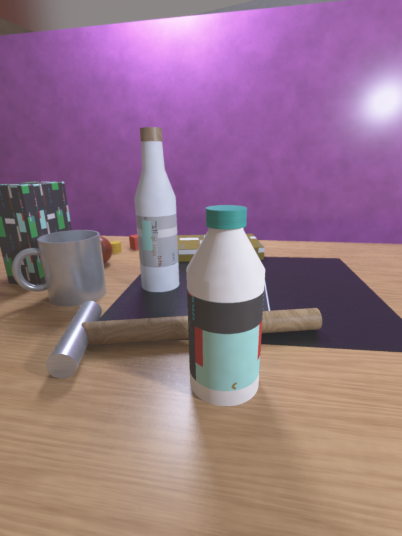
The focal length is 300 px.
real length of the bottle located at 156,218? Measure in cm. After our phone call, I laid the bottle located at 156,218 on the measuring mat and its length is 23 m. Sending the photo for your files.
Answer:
Roughly 23 centimeters. The 23 m figure must have the wrong number or unit.
